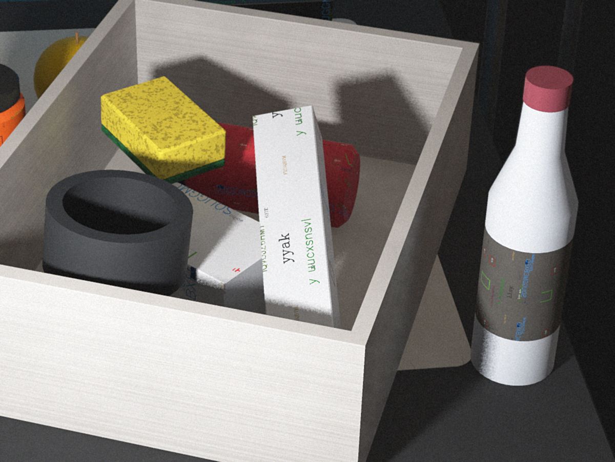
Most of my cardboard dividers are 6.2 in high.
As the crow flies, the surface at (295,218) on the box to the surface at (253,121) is 3.8 in.
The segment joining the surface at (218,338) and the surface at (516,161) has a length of 9 in.
